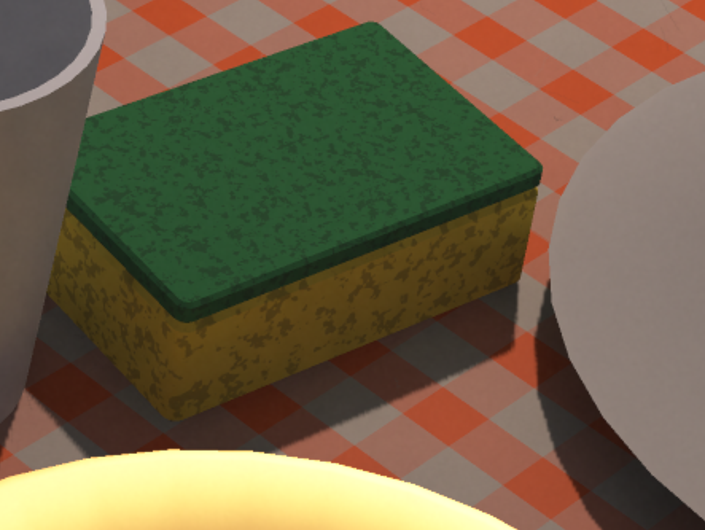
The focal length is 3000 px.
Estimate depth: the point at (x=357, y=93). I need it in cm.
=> 71.3 centimetres
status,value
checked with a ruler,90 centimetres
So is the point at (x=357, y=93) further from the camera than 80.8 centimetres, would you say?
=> yes
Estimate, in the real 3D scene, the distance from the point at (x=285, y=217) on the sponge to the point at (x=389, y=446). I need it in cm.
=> 7.1 centimetres
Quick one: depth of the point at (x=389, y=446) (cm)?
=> 85 centimetres
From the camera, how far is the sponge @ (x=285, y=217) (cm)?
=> 85 centimetres
